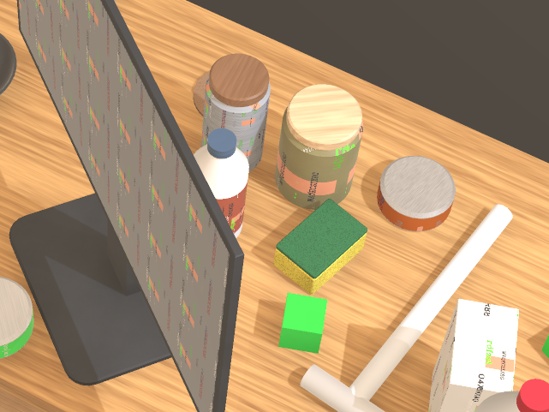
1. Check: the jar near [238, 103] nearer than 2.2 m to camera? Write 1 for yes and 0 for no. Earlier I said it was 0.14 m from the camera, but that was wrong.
1
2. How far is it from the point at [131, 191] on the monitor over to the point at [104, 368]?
0.26 m.
